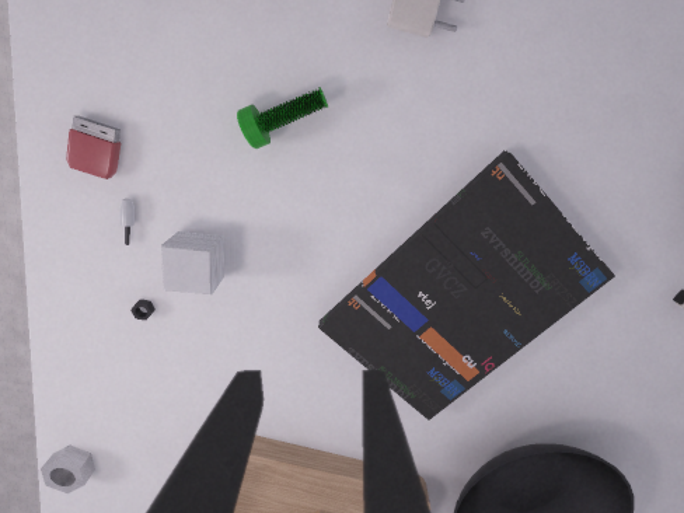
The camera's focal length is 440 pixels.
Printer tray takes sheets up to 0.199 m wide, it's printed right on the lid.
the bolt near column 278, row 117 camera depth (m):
0.322
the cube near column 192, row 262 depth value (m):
0.345
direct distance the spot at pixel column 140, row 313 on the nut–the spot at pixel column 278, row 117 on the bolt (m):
0.218
